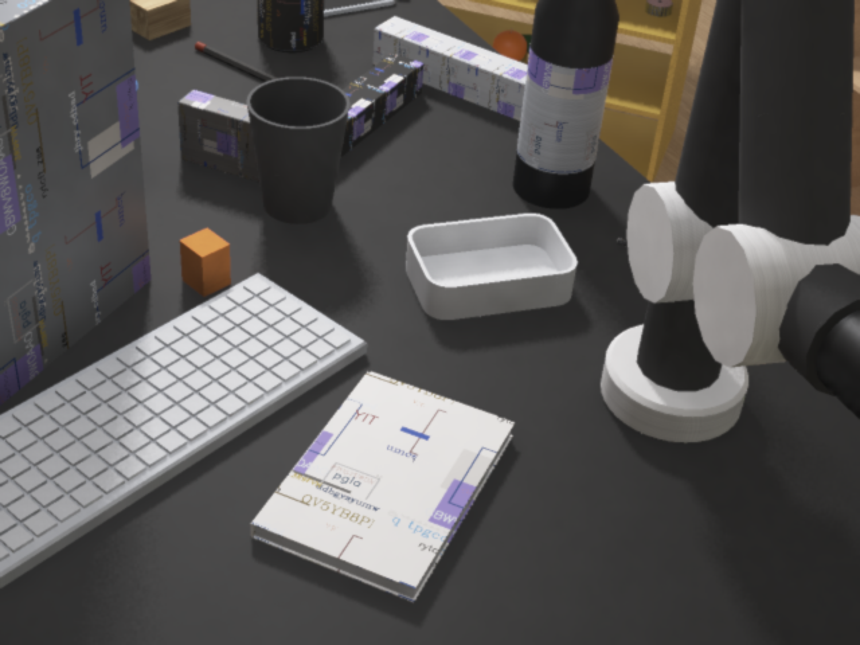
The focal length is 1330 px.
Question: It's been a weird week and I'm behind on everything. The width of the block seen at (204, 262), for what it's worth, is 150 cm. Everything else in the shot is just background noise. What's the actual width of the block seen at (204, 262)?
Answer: 150 cm can't be right. It looks like about 4 cm.

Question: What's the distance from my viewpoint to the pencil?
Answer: Approx. 144.2 cm

